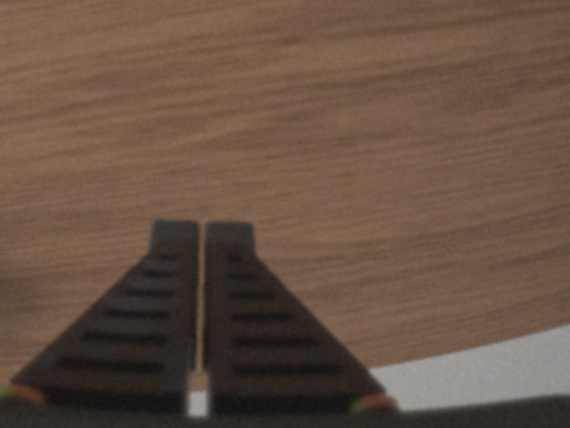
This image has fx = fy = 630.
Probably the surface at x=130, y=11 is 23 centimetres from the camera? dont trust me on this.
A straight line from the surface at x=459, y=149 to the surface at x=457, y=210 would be 3 centimetres long.
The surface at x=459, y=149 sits 24 centimetres from the camera.
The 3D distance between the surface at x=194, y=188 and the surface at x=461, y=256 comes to 12 centimetres.
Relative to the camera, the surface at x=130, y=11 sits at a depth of 19 centimetres.
